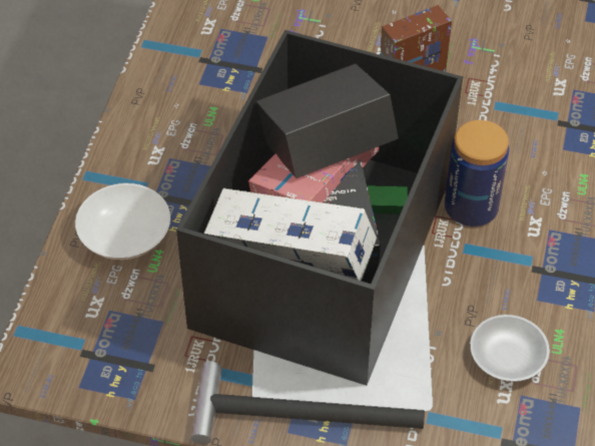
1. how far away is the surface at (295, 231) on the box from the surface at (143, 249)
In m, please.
0.33 m.
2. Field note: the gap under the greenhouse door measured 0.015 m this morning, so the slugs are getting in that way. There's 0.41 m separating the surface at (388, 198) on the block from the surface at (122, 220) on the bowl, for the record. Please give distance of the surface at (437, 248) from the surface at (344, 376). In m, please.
0.28 m.
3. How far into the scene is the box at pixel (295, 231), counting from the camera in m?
1.89 m.
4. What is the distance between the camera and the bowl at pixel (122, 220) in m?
2.18 m.
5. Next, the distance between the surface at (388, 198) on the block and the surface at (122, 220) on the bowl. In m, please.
0.41 m.
